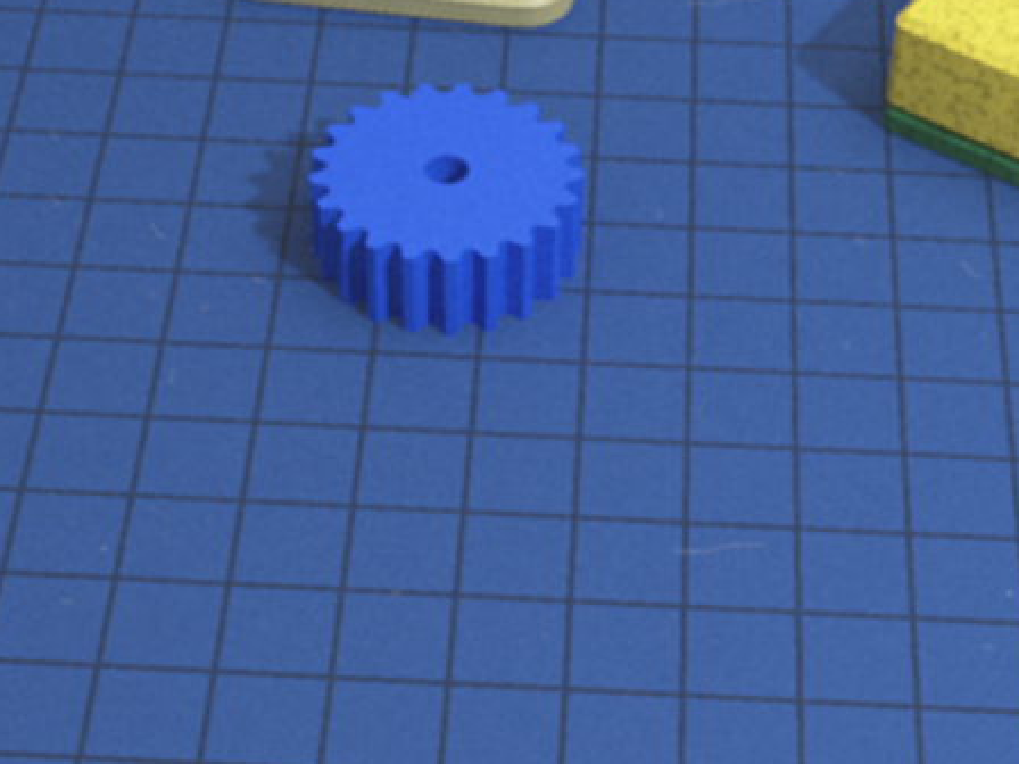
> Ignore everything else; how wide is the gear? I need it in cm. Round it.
5
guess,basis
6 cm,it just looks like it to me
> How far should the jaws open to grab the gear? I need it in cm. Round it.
5
